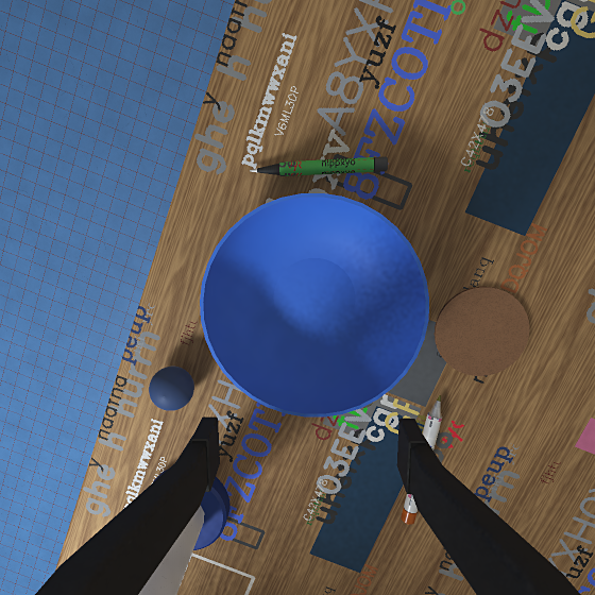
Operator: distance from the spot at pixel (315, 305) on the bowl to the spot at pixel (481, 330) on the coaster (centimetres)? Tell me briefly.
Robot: I'd say 16cm.
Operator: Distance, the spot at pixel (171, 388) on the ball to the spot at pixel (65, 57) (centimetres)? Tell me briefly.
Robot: Somewhere around 95.9cm.
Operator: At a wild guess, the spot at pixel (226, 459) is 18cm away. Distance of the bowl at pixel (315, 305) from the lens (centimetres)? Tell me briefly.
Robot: 42.6cm, roughly.
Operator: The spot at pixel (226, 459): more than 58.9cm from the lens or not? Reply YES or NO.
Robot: NO
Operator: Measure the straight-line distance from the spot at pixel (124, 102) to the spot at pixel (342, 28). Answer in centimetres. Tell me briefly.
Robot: My estimate is 80.1cm.
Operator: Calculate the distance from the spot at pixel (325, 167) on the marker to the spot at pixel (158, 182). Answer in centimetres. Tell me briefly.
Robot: Close to 76.1cm.
